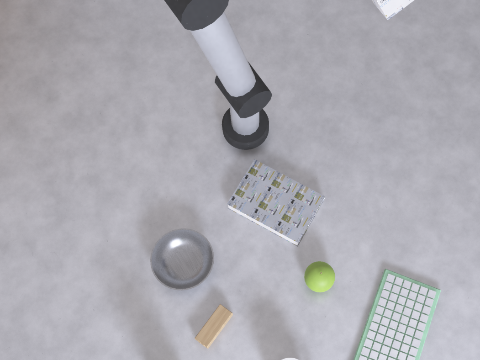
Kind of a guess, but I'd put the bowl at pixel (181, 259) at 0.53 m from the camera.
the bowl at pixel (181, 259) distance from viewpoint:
1.45 m
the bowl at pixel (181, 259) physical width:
0.14 m
